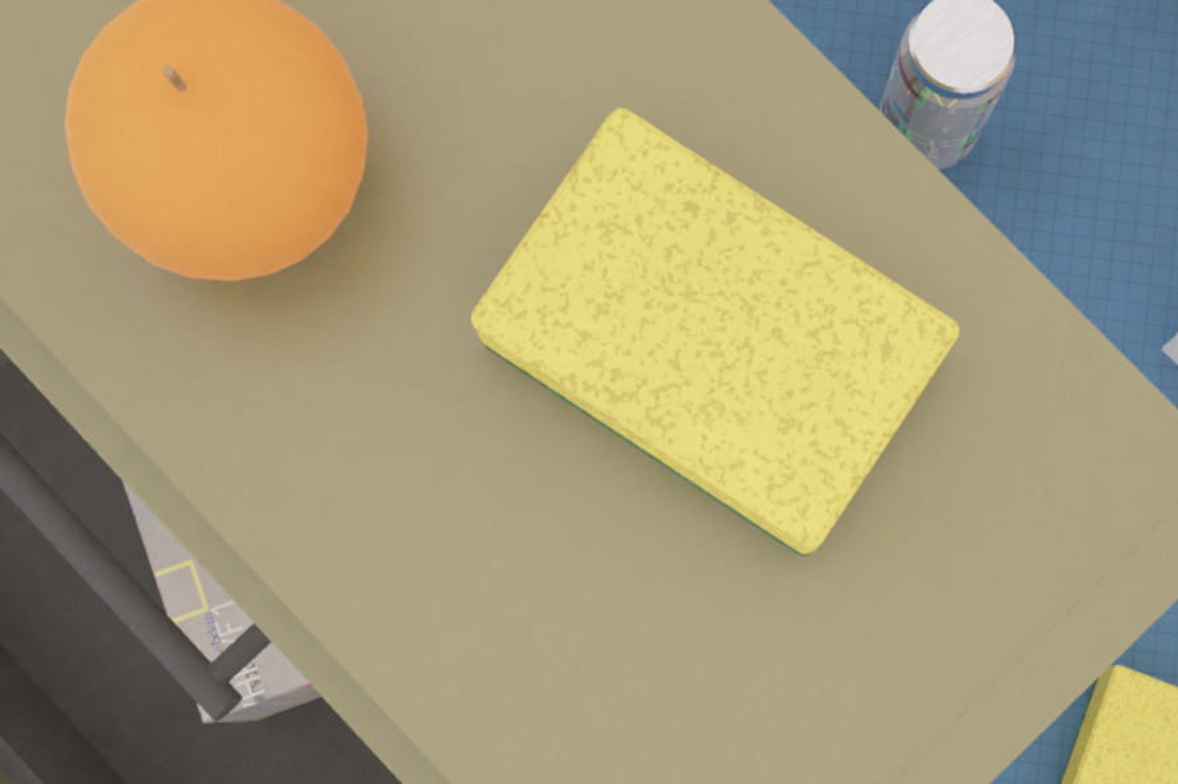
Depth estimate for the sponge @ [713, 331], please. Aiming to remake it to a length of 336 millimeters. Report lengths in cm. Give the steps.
True span ~ 10.3 cm
Endpoints: (539, 215), (885, 444)
Span in the image = sqrt((885 - 539)**2 + (444 - 215)**2) = 415 px
Focal length ~ 1720 px
Depth = focal length * true span / span in the image = 1720 * 10.3 / 415 = 42.7 cm
